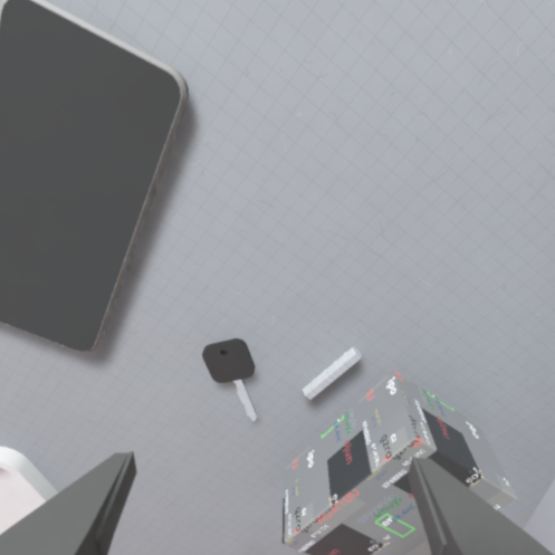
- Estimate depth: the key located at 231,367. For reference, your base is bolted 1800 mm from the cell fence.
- 240 mm
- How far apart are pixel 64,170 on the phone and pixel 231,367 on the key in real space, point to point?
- 132 mm
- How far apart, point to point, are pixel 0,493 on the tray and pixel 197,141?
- 288 mm
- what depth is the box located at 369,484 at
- 212 mm
